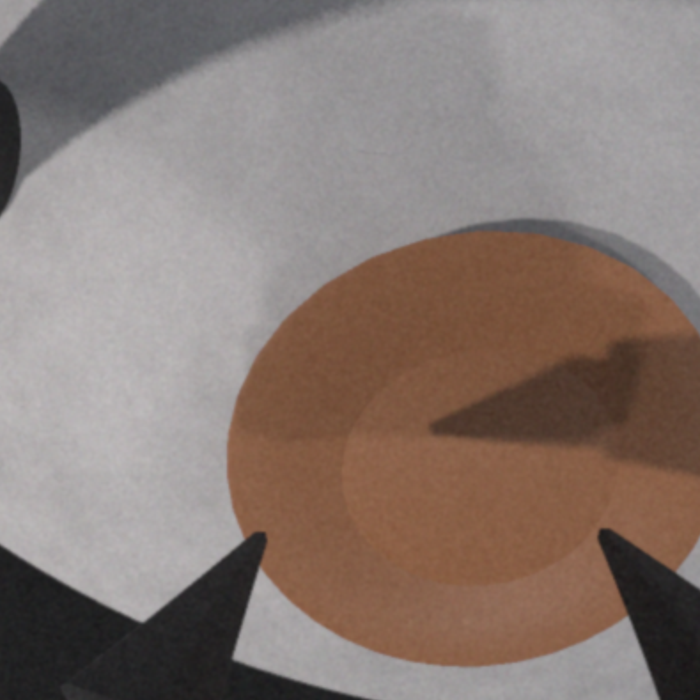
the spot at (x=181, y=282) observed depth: 20cm.
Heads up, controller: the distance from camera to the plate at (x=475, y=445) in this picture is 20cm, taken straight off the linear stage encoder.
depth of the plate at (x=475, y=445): 20cm.
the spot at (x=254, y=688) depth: 54.4cm.
